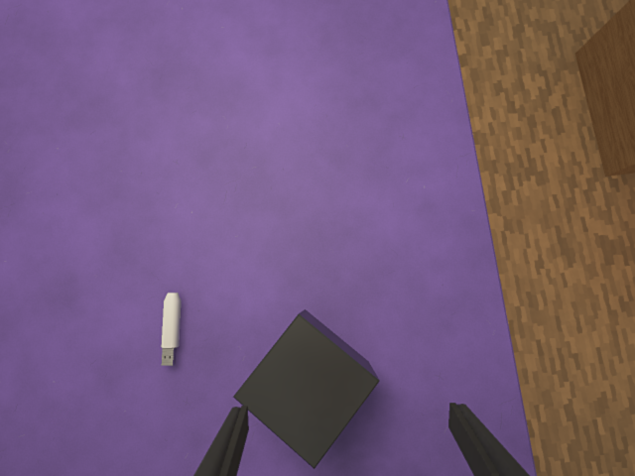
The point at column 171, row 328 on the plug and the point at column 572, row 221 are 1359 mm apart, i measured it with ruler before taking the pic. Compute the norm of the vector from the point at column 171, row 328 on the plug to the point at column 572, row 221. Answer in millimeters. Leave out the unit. 1359
